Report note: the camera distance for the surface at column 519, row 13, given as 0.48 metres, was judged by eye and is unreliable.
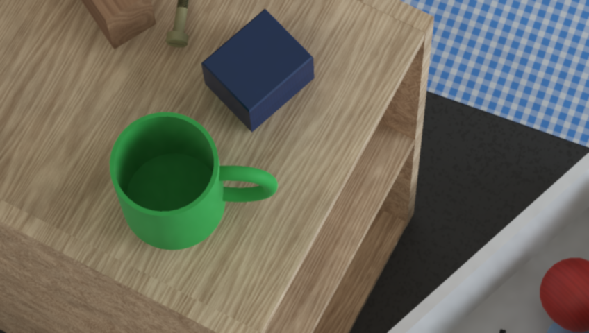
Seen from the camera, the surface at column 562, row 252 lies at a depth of 1.93 metres.
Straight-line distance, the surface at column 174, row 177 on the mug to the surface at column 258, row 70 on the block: 0.09 metres.
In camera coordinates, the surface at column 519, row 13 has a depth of 2.74 metres.
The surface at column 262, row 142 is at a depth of 1.46 metres.
